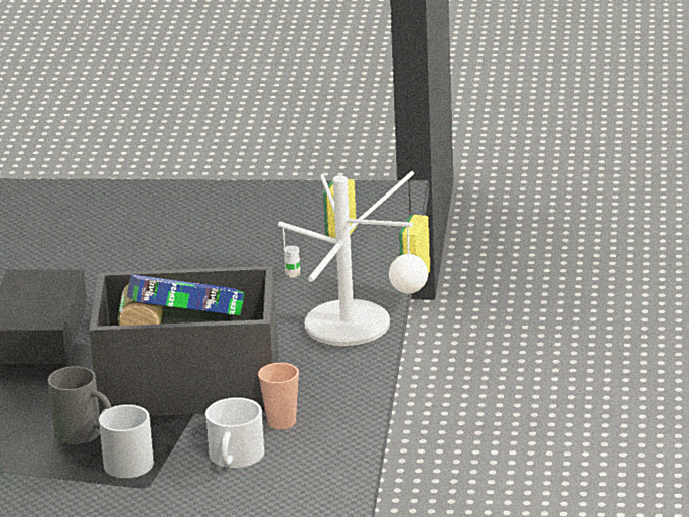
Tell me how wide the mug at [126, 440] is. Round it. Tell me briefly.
Close to 8 cm.
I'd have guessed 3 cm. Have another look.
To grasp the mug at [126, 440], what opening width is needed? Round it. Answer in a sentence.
I'd say 8 cm.
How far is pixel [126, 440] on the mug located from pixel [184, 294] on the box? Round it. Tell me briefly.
Straight line: 31 cm.
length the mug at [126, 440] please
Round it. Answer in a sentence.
That's around 12 cm.
